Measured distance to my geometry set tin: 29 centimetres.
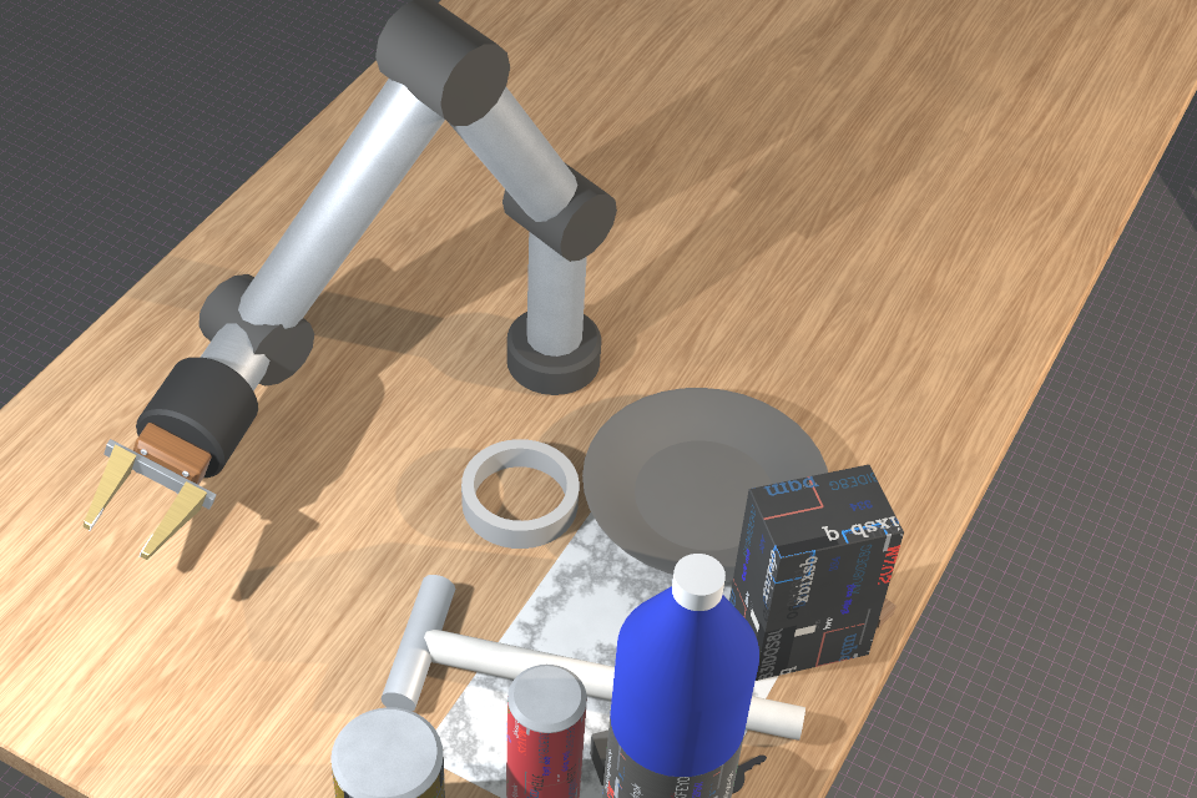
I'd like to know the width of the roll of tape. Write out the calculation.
Depth ≈ 141.8 cm
Opposite edges: (461, 493), (577, 493)
Span in pixels = 577 - 461 = 116 px
Focal length ≈ 1750 px
True span = depth · span in pixels / focal length = 141.8 · 116 / 1750 = 9.4 cm
